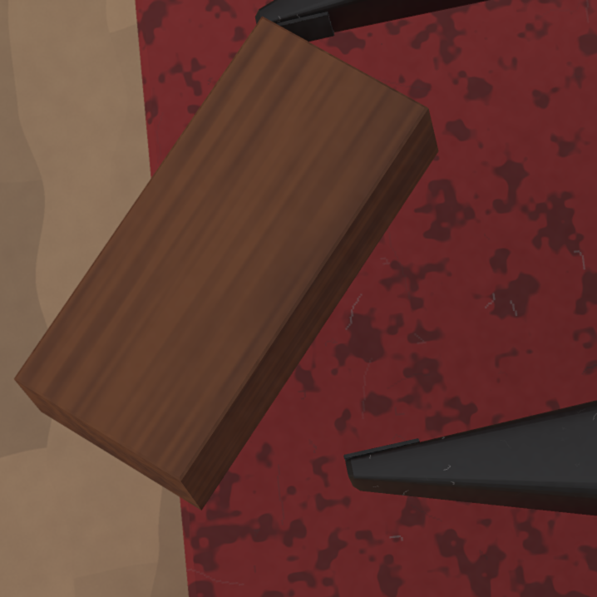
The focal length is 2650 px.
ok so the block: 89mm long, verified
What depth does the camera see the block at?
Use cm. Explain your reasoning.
Real size ≈ 8.9 cm (as stated)
Edge pixels: (104, 450), (356, 68)
Apparent size = √((356 - 104)² + (450 - 68)²) = 458 px
Depth = focal length × real size / apparent size = 2650 × 8.9 / 458 = 51.5 cm
